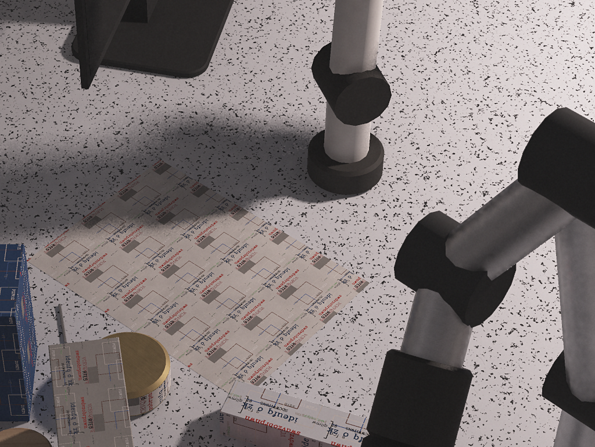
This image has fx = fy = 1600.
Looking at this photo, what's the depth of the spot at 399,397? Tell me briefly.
Maybe 1162 millimetres.
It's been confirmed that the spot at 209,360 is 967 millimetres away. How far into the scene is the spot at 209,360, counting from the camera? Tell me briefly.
You said it's 967 millimetres.
